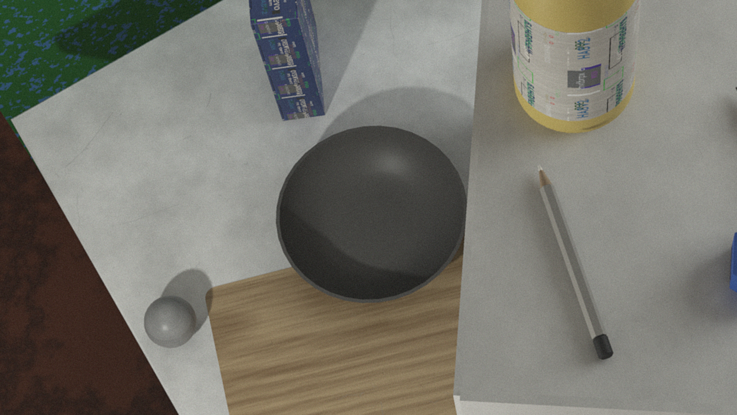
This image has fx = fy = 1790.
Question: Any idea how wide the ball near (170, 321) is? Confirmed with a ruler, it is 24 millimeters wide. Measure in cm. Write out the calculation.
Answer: Real size = 2.4 cm, as given
So the width is 2.4 cm.
